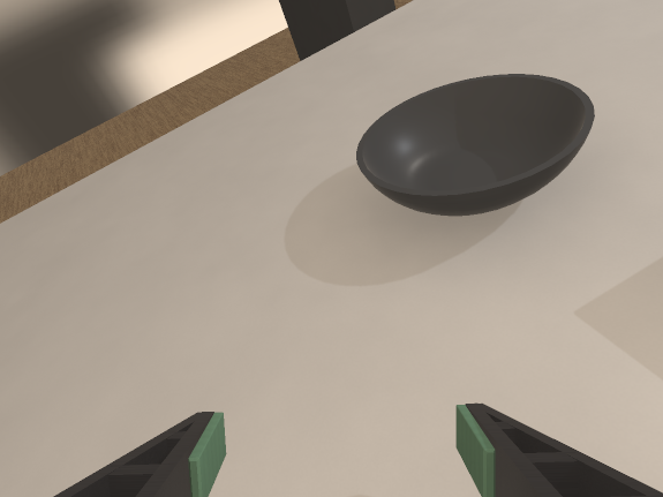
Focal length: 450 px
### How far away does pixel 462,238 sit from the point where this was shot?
0.184 m, roughly.

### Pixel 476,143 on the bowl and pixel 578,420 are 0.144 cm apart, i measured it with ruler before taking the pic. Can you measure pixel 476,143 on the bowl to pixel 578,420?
About 0.144 m, going by the photo. Is 0.144 cm a typo?

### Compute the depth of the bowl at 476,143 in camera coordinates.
Estimated at 0.224 m.

